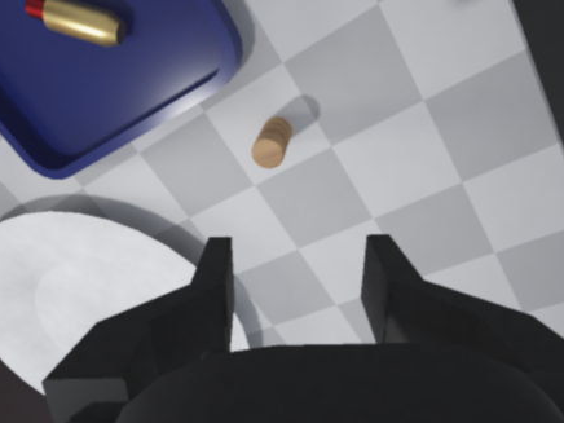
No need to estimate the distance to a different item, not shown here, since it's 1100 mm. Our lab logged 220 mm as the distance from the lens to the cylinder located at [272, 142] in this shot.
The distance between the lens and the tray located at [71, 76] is 252 mm.
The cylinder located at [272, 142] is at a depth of 220 mm.
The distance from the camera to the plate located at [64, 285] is 345 mm.
